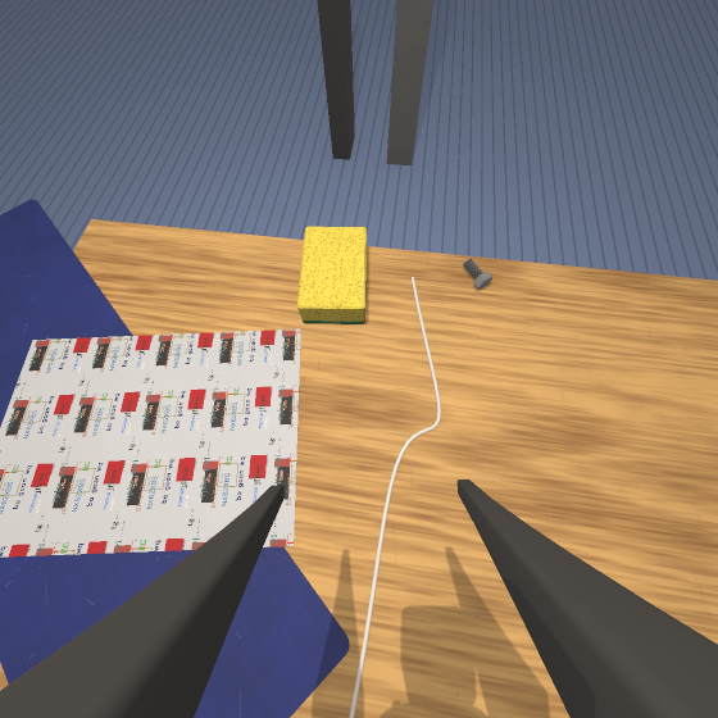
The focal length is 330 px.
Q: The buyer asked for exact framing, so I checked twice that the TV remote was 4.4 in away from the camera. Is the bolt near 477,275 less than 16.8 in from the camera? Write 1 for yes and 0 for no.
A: 1
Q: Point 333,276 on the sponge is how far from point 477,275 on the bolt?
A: 6.4 in
